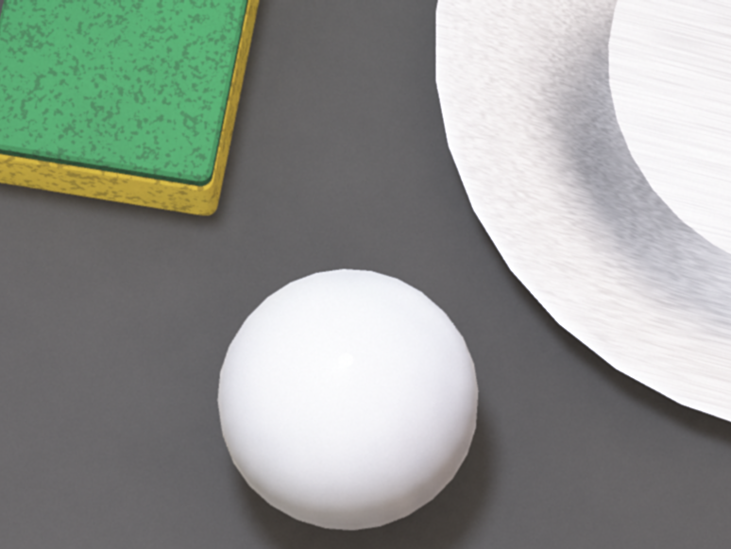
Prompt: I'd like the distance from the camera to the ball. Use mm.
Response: ~831 mm

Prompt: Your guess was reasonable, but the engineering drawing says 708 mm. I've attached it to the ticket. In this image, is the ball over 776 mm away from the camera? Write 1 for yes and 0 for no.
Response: 0

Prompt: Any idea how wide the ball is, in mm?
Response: ~56 mm

